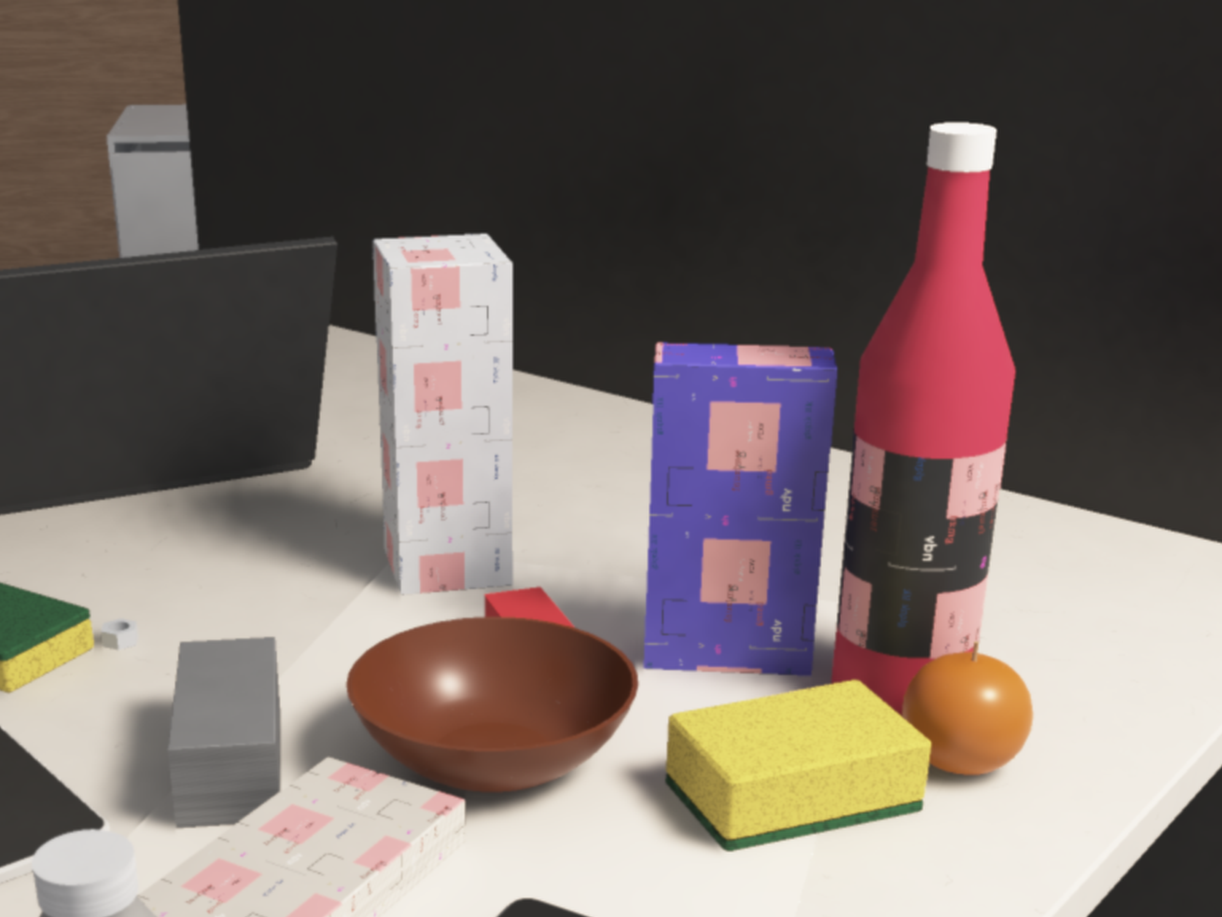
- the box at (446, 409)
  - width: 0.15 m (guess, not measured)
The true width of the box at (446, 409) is 0.08 m.
